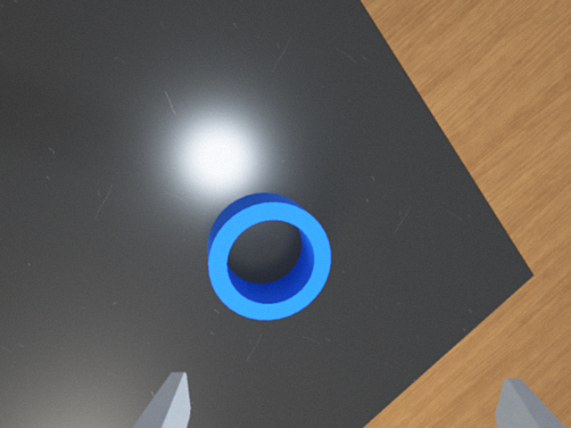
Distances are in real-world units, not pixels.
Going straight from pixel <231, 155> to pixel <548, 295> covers 177 centimeters.
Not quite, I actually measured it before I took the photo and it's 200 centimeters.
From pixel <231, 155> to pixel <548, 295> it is 200 centimeters.
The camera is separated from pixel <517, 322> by 192 centimeters.
